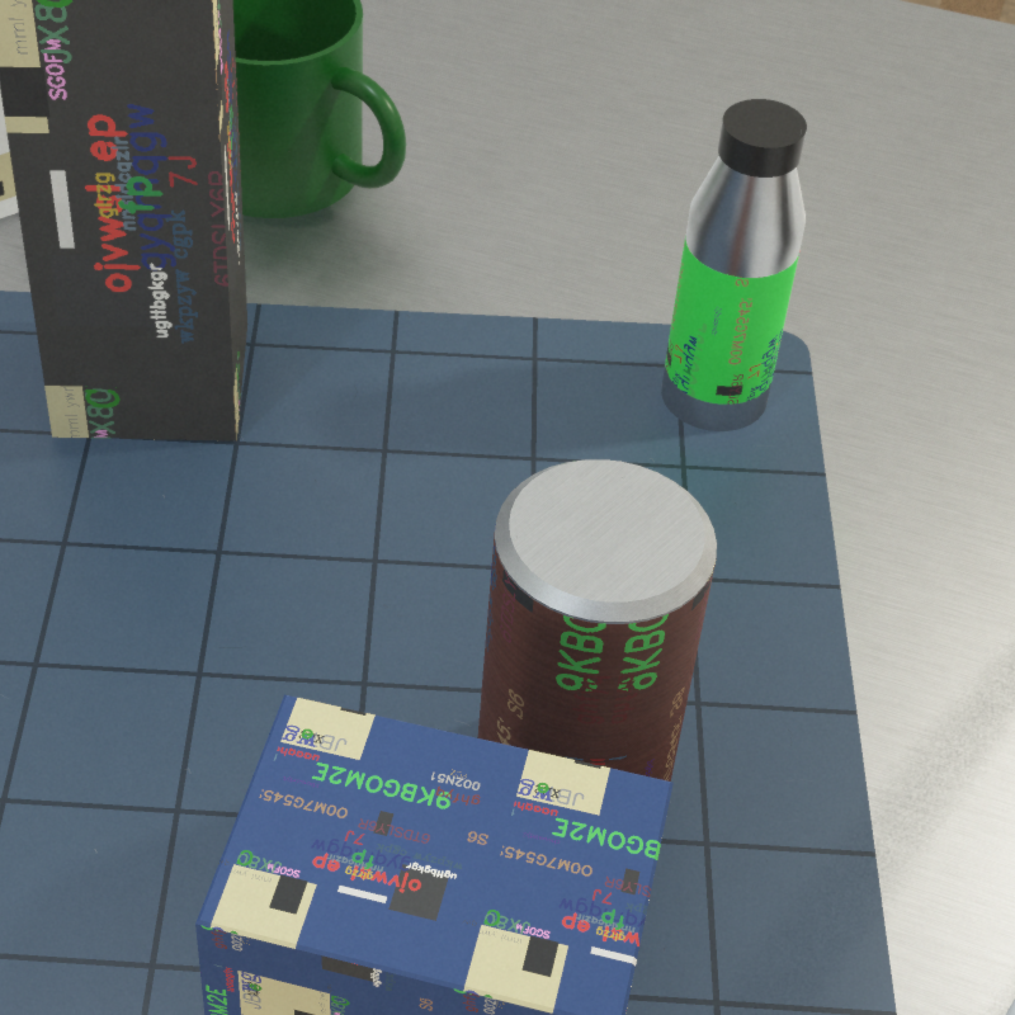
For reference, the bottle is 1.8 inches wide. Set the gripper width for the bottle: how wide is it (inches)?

1.8 inches

